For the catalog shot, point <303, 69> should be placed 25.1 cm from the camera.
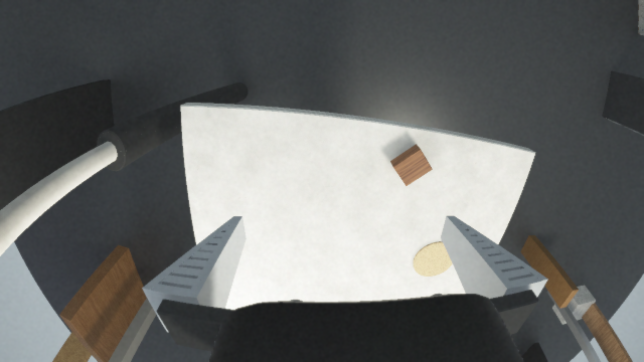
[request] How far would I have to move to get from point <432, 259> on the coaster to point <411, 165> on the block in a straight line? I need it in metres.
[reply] Around 0.237 m.
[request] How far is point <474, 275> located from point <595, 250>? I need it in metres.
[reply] ~2.895 m
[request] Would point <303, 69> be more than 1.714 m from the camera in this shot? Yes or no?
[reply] no
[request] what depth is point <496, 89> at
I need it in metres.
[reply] Approximately 1.121 m.
